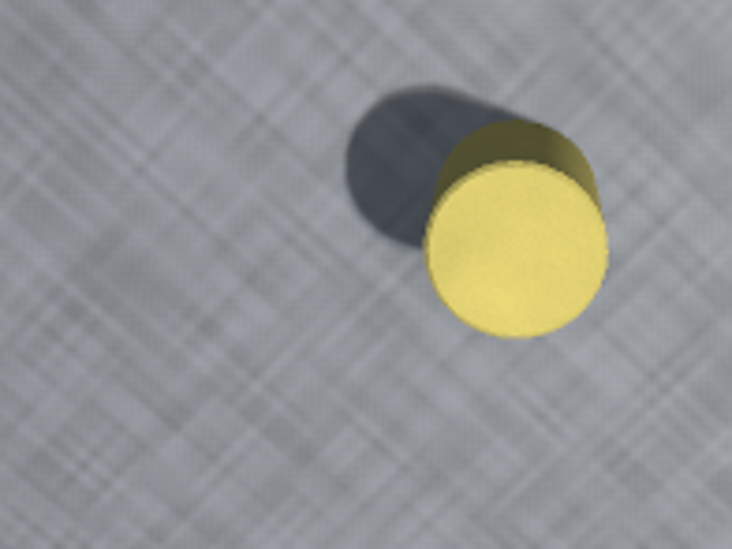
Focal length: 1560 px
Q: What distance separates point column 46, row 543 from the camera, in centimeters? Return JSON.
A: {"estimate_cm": 46}
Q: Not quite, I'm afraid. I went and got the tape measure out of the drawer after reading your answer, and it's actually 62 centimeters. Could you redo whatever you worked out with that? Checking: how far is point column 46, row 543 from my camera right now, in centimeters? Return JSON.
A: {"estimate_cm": 62}
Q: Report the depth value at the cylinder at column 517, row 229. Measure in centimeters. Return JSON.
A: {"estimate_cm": 49}
